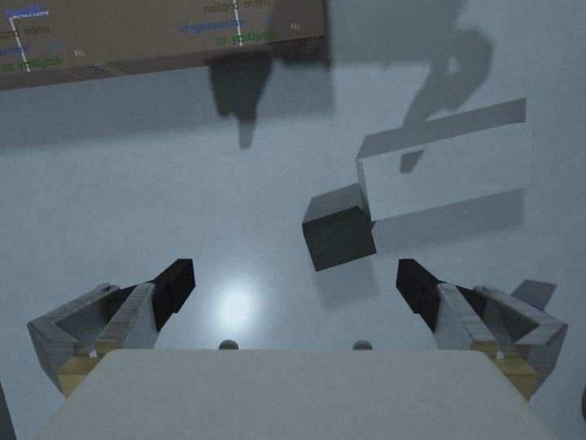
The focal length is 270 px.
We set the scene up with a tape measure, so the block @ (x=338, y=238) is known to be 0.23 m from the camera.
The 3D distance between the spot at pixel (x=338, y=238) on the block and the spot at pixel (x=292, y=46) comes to 0.15 m.
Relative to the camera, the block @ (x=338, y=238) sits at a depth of 0.23 m.
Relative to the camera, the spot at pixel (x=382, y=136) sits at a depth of 0.24 m.
